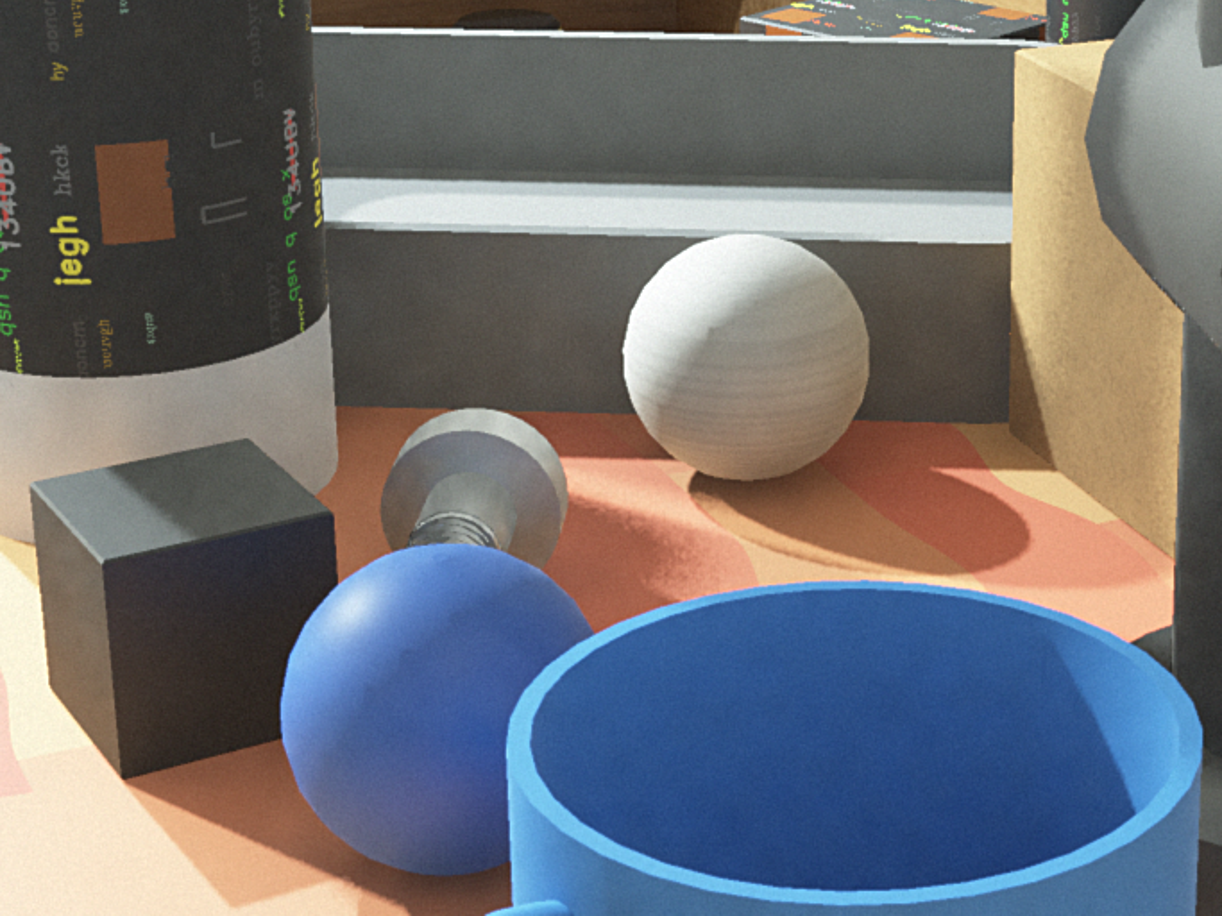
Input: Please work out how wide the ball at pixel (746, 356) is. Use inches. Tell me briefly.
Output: About 2.2 inches across.
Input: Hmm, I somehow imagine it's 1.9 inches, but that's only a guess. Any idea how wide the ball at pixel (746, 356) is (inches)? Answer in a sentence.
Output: My estimate is 2.2 inches.
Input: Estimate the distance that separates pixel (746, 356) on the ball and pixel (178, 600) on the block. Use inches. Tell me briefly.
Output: About 6.1 inches, straight-line.
